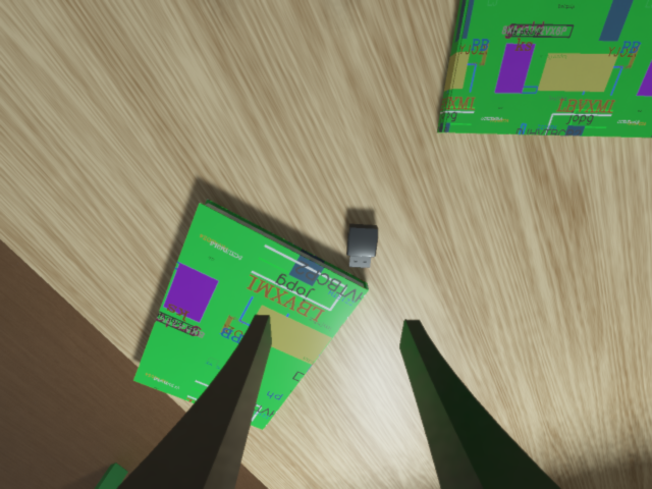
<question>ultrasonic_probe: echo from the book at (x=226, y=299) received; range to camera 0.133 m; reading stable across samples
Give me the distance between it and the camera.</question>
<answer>0.133 m</answer>
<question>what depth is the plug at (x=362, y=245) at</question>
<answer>0.12 m</answer>
